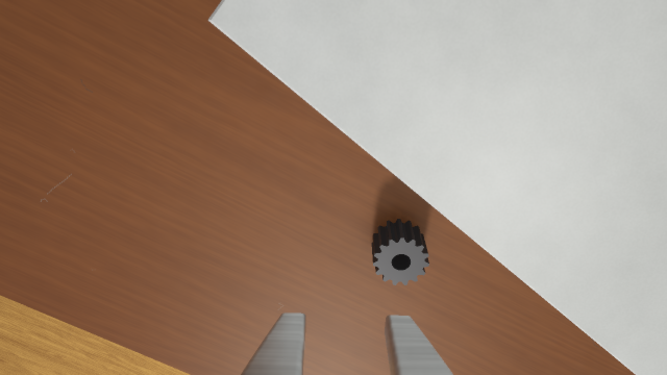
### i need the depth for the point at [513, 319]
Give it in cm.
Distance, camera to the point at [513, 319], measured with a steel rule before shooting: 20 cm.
I'll go with the given 20 cm.

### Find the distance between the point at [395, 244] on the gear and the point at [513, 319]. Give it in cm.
I get 6.6 cm.

